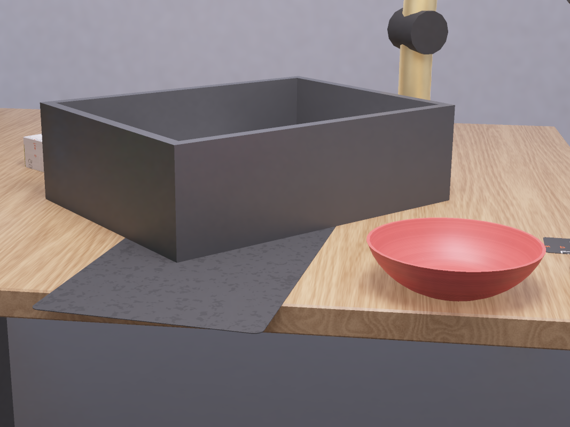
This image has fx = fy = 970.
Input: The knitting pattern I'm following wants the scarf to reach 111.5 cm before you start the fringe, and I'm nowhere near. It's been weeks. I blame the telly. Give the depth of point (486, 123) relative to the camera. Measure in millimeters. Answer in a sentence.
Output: Its depth is about 4196 millimetres.
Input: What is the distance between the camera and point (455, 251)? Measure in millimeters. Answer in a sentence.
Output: The depth is 961 millimetres.
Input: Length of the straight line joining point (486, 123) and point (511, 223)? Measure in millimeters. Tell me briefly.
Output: Around 3169 millimetres, point to point.
